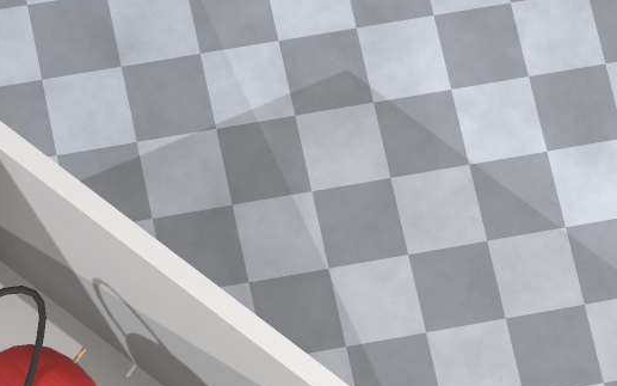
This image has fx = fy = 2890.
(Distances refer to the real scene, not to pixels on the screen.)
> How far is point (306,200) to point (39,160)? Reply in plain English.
Straight line: 29 cm.
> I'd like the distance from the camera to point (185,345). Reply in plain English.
About 170 cm.
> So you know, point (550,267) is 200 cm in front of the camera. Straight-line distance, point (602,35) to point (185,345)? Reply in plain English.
It comes to 42 cm.
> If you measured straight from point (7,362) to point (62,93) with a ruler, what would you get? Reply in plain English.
Straight line: 28 cm.
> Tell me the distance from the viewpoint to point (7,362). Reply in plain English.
178 cm.
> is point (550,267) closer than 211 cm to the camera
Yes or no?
yes
